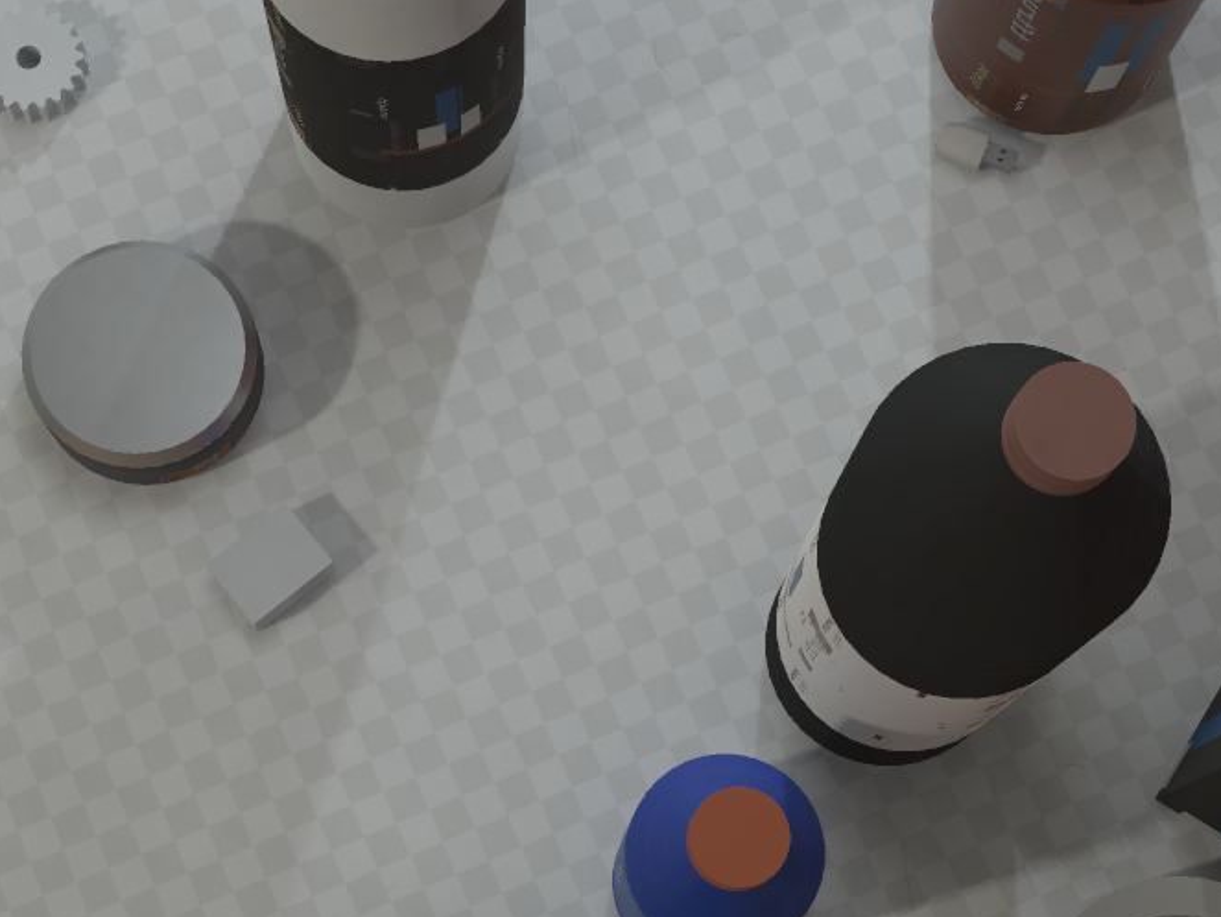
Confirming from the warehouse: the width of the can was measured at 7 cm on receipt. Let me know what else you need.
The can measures 7 cm across.
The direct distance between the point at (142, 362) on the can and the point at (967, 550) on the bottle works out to 30 cm.
